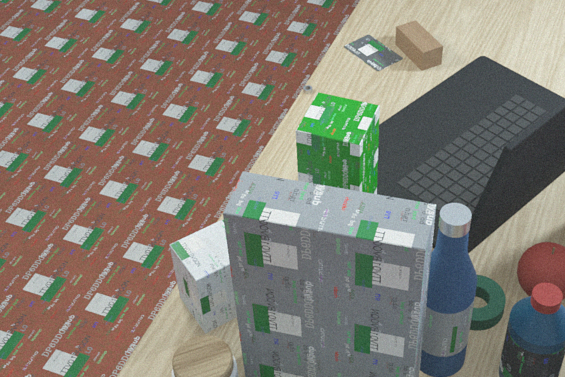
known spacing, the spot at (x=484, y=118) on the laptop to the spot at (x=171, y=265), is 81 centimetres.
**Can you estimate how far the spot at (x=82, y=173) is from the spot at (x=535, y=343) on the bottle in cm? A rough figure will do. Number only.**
134

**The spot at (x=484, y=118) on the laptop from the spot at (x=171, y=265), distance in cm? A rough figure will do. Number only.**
81

